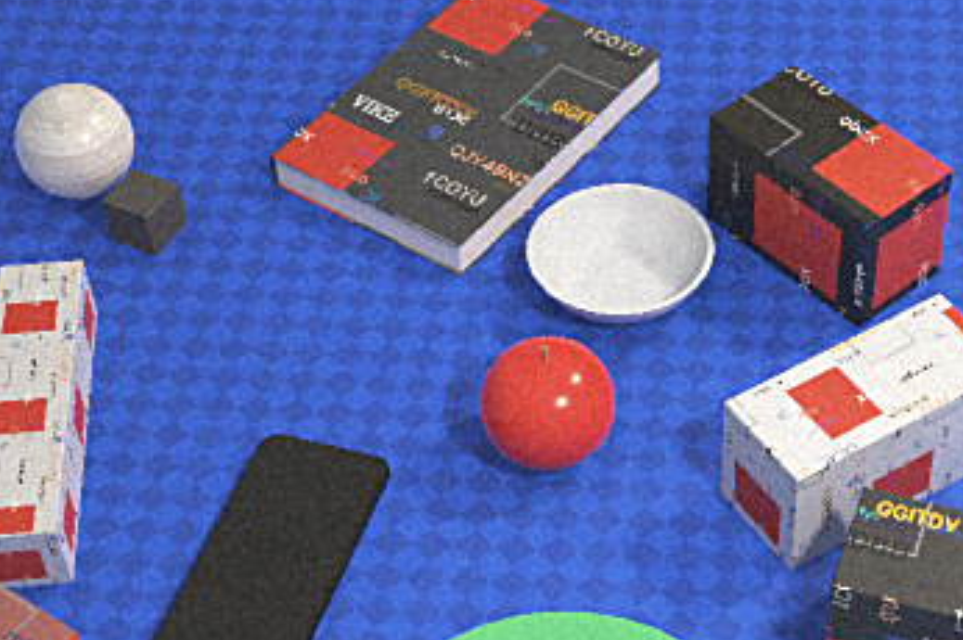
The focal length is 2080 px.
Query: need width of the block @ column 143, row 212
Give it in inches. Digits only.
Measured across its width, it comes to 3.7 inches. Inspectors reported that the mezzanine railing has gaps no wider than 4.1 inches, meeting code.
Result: 3.7
